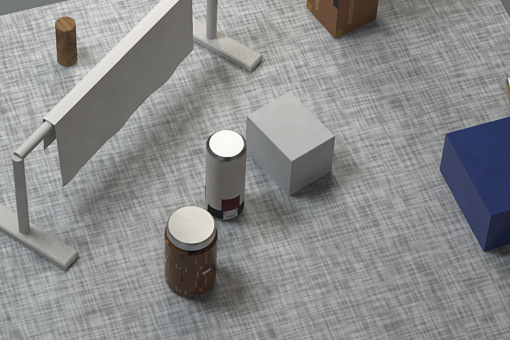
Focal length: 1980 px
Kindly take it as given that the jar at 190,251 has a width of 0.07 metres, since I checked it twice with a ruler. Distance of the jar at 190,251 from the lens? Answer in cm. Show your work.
Real size = 7.0 cm (given)
Endpoints: (165, 251), (216, 251)
Size in pixels = 216 − 165 = 51 px
Distance from the camera = focal length × real size / size in pixels = 1980 × 7.0 / 51 = 271.8 cm
